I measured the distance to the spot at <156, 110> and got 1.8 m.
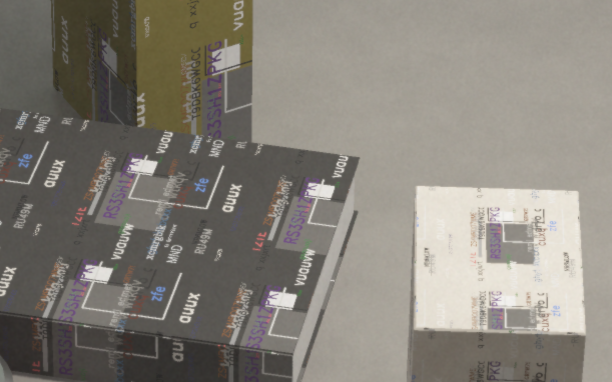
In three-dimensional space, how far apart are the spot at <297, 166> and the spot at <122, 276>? 0.12 m
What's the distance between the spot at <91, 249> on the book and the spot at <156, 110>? 0.11 m
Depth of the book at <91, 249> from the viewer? 1.72 m
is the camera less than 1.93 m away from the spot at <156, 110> Yes
